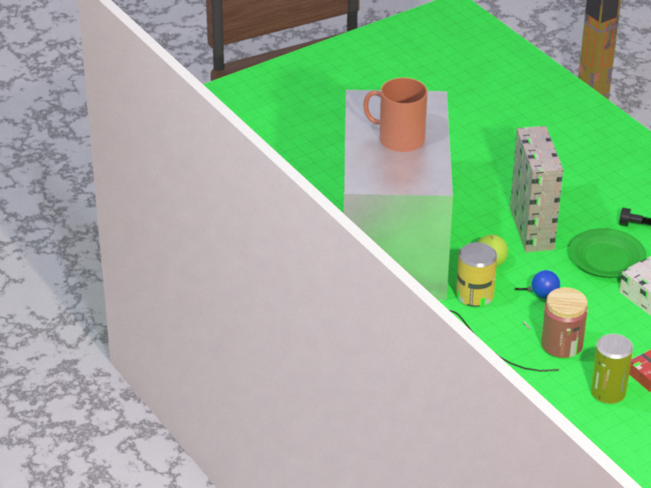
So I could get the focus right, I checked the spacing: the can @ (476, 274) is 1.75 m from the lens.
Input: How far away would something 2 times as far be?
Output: 3.5 m
